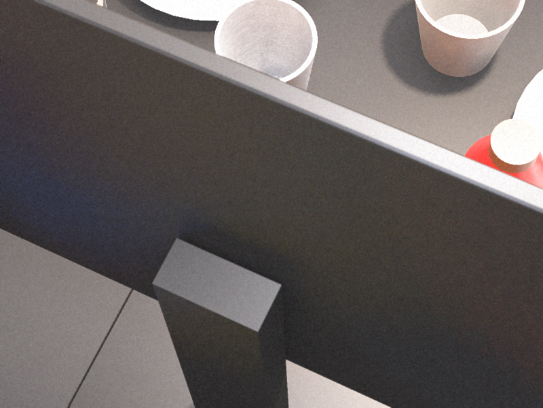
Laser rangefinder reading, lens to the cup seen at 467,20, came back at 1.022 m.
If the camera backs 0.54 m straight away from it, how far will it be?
1.562 m.

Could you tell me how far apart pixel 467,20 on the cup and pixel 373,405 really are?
About 0.324 m.

